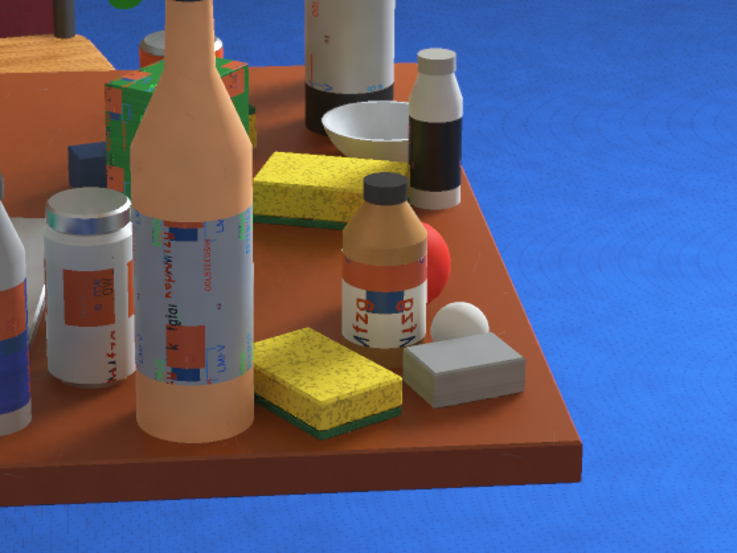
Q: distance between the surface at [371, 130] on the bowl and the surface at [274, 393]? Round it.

54cm

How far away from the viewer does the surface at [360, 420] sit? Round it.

166cm

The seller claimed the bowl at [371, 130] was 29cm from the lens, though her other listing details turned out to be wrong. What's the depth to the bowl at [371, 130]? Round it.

217cm

